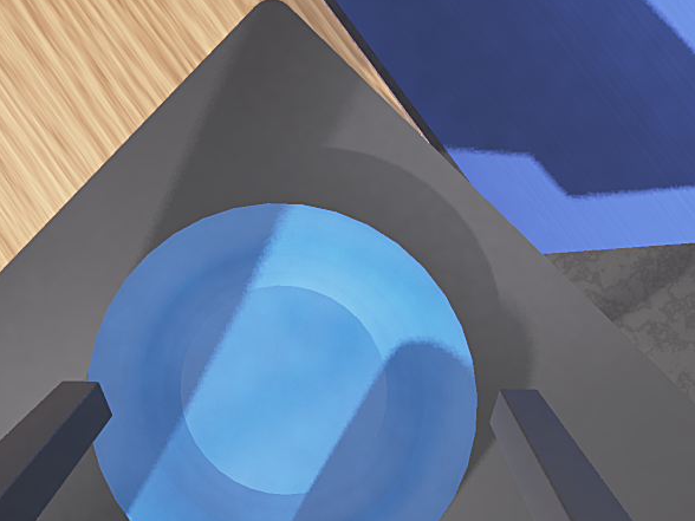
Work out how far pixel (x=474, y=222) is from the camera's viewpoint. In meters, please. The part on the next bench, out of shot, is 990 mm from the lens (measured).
0.221
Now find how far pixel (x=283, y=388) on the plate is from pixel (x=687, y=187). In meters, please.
0.586
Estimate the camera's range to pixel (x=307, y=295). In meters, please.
0.218
